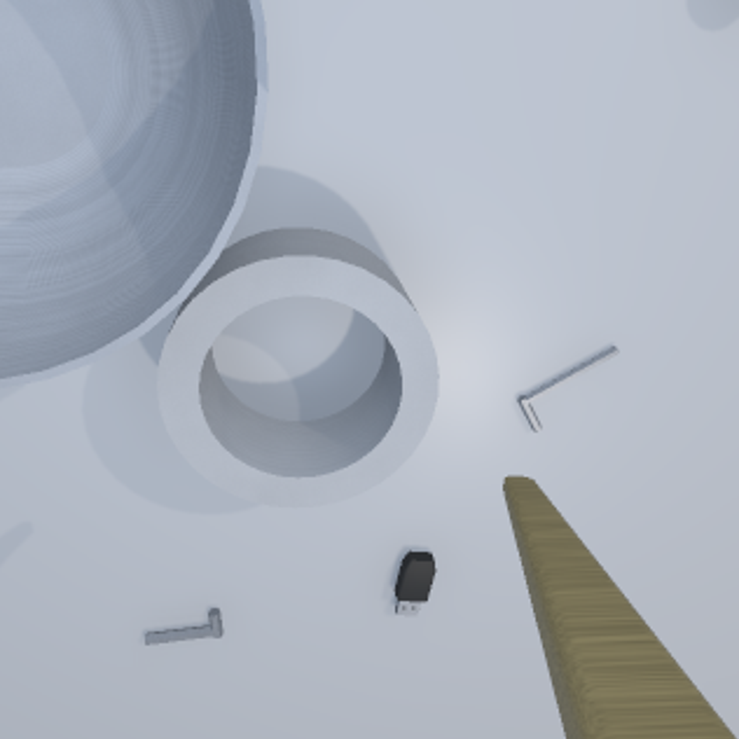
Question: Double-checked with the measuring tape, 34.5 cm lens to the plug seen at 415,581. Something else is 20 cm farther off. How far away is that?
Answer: 54.5 cm

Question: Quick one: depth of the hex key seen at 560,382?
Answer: about 31.4 cm

